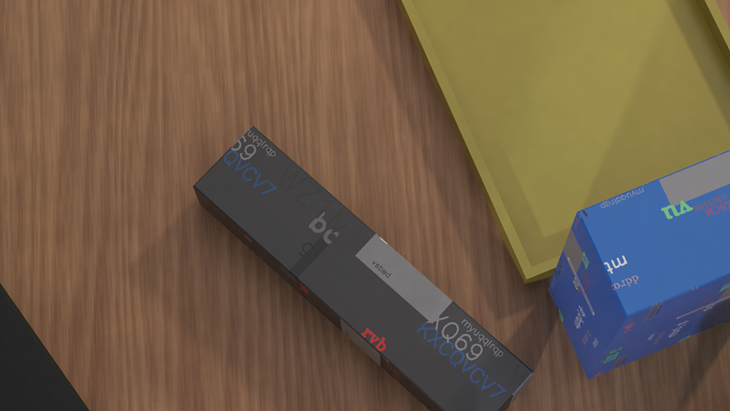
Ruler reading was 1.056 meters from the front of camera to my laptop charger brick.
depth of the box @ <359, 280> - 0.927 meters
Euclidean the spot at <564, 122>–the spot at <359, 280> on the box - 0.158 meters
